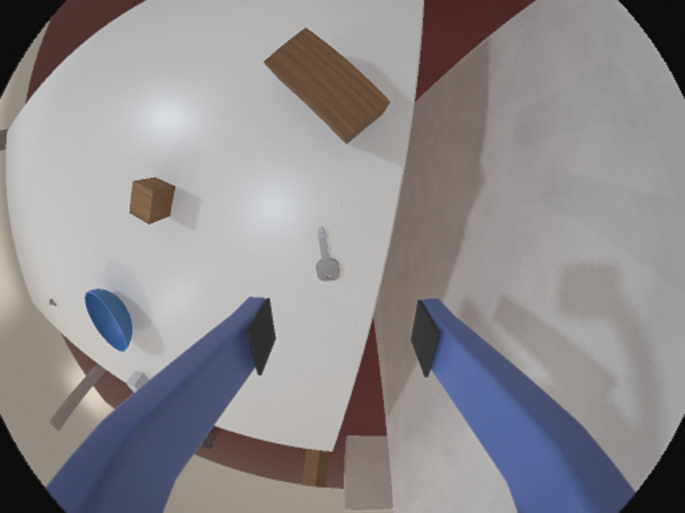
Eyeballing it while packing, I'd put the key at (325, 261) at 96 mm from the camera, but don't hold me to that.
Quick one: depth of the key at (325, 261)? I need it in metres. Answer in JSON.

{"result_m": 0.206}

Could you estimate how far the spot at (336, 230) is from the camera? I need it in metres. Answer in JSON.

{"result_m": 0.198}

